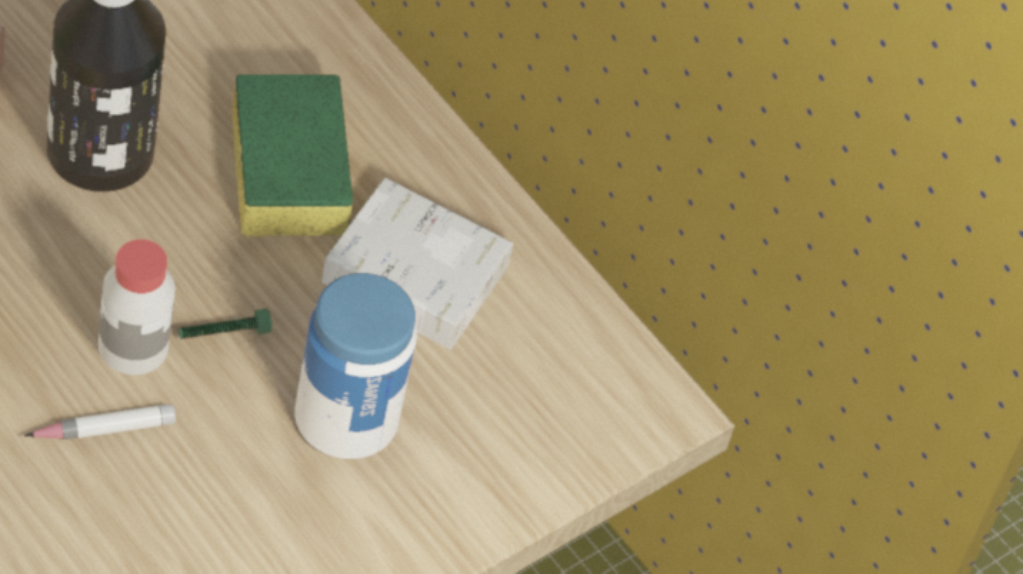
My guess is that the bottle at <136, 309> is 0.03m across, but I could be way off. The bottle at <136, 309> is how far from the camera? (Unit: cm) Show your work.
Real size ≈ 4.2 cm
Endpoints: (101, 303), (172, 309)
Apparent size = √((172 - 101)² + (309 - 303)²) = 71 px
Focal length ≈ 3300 px
Depth = focal length · real size / apparent size = 3300 · 4.2 / 71 = 195.2 cm
